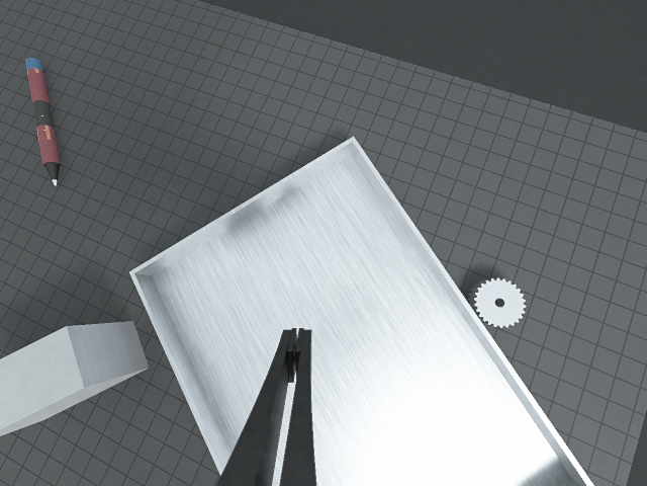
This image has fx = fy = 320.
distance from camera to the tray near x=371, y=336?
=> 22.1 centimetres
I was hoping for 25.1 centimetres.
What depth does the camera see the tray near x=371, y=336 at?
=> 22.1 centimetres
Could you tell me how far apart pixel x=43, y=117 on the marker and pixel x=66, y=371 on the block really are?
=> 22 centimetres
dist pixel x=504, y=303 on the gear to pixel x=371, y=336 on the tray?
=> 8.8 centimetres
